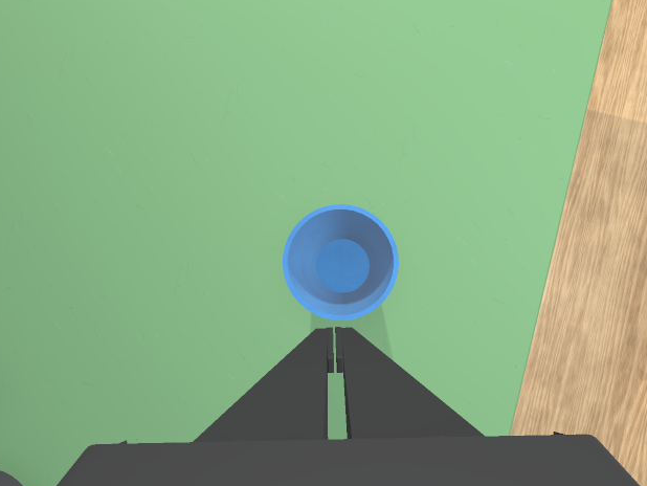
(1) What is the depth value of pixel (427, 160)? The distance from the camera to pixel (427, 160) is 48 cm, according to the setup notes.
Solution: 48 cm.
